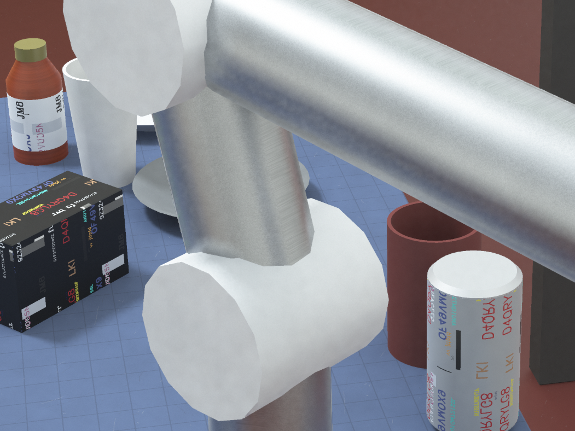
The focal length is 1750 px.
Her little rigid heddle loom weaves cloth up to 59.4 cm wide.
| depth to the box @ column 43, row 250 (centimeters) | 139 |
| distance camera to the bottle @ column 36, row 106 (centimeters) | 165.7 |
